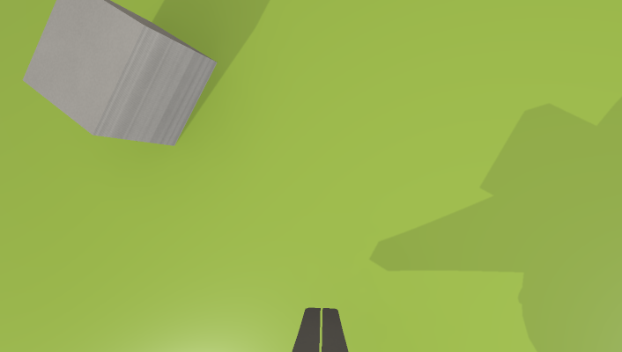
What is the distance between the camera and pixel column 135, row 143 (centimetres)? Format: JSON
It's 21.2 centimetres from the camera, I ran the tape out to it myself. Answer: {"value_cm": 21.2}
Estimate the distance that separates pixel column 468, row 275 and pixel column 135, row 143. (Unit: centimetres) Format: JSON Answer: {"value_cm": 17.7}
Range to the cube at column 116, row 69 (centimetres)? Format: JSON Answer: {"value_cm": 15.4}
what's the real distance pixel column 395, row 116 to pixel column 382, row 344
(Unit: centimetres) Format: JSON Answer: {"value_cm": 9.7}
